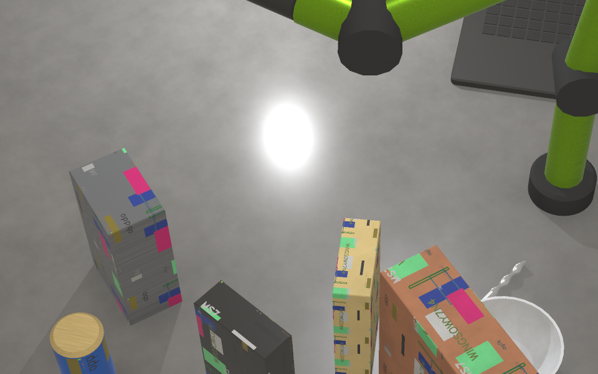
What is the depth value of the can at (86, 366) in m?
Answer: roughly 1.31 m
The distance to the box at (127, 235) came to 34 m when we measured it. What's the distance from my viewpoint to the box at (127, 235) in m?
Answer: 34 m can't be right. It looks like about 1.36 m.
